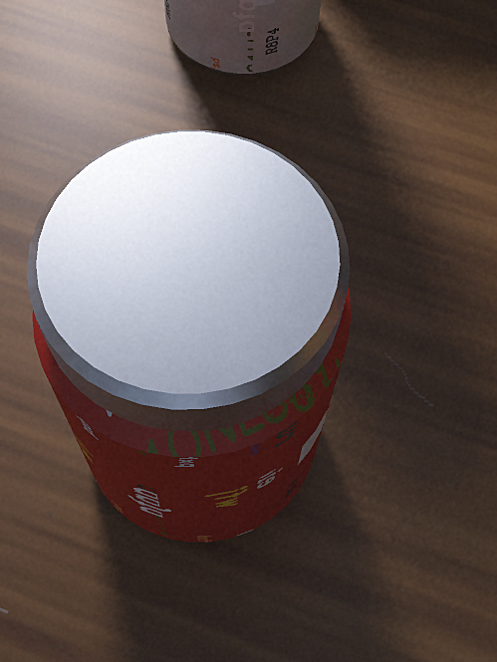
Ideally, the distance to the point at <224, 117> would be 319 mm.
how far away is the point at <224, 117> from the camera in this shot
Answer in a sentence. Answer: The camera is 292 mm from the point at <224, 117>.
